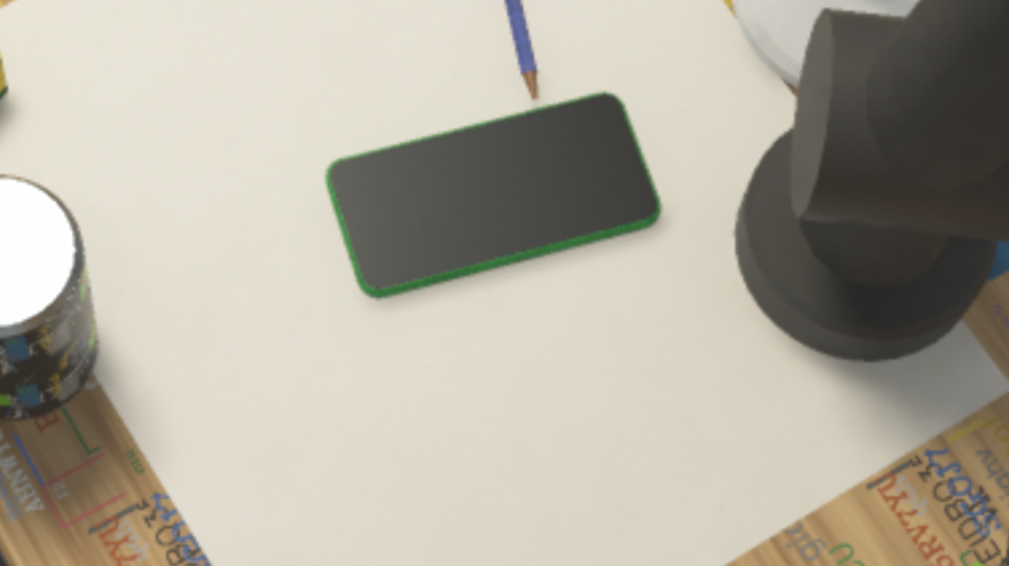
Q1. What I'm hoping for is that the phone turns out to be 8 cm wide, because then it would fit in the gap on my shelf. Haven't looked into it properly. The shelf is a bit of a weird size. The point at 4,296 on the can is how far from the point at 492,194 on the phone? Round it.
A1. 25 cm

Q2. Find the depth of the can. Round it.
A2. 103 cm

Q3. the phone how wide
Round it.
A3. 7 cm

